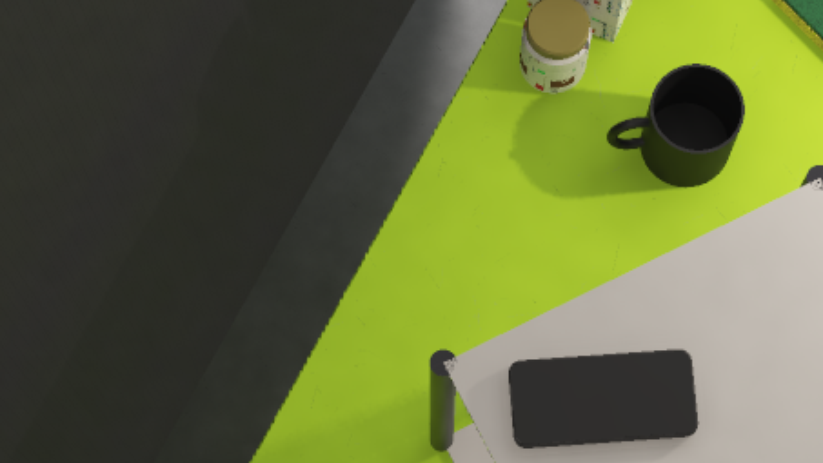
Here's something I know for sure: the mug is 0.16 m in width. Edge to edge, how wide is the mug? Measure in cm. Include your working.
True size = 16.0 cm (given)
Answer: 16.0 cm
